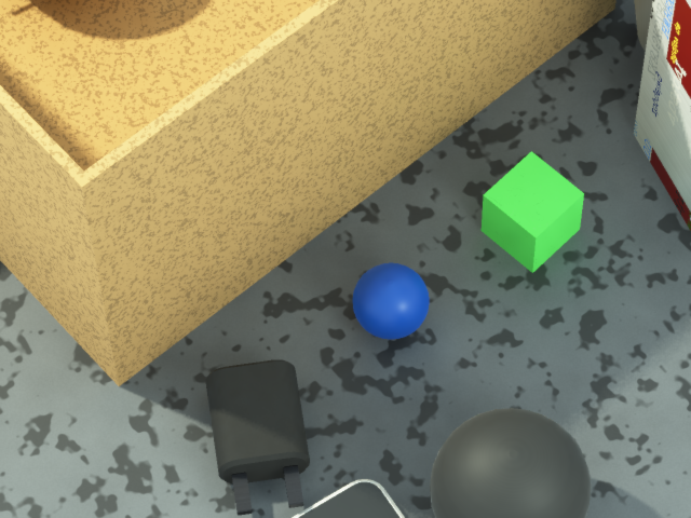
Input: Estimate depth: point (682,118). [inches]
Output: 47.4 inches.
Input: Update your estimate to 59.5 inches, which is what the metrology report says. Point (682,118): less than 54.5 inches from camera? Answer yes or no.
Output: No.
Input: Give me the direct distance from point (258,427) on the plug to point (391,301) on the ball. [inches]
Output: 4 inches.
